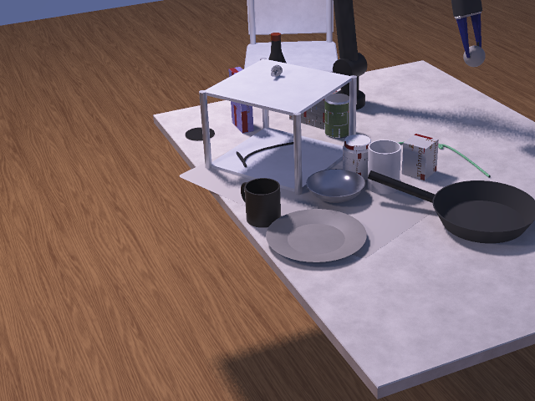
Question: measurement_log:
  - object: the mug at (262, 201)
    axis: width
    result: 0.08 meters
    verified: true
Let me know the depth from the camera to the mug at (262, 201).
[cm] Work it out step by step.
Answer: Actual span ≈ 8.0 cm (your figure)
Edges: (245, 203), (280, 201)
Span in pixels = √((280 - 245)² + (203 - 201)²) = 35 px
Focal length ≈ 840 px
Depth = focal length × actual span / span in pixels = 840 × 8.0 / 35 = 192.0 cm
